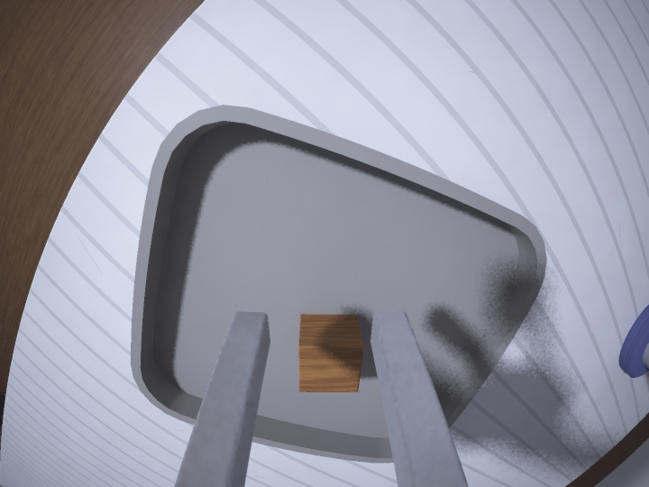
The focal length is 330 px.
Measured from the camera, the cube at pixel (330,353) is 6 in away.
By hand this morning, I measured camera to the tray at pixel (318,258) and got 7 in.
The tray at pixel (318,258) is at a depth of 7 in.
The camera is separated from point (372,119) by 6 in.
